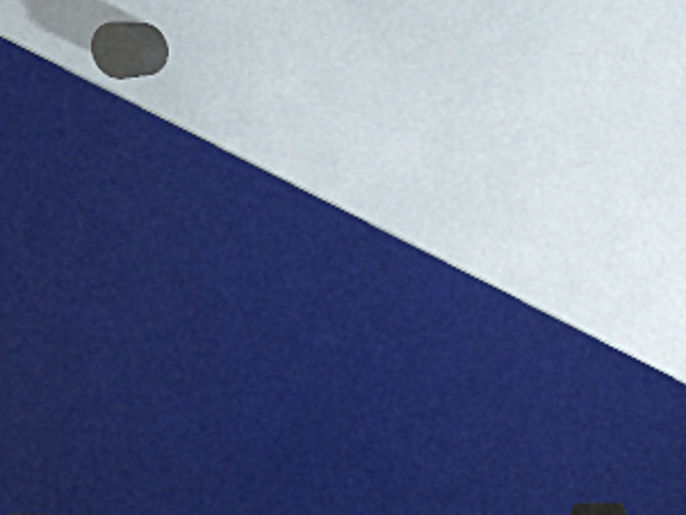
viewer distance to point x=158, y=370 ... 1.379m
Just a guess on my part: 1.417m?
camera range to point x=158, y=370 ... 1.379m
